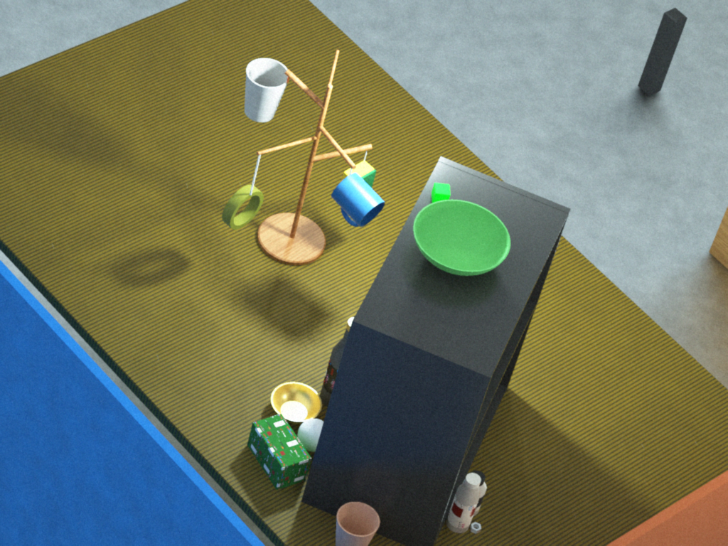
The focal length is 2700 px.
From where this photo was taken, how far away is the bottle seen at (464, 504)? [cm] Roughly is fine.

Around 529 cm.

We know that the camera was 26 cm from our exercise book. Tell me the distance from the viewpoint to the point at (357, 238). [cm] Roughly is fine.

The point at (357, 238) sits about 586 cm away.

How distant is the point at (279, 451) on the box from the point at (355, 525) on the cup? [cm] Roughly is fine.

About 21 cm apart.

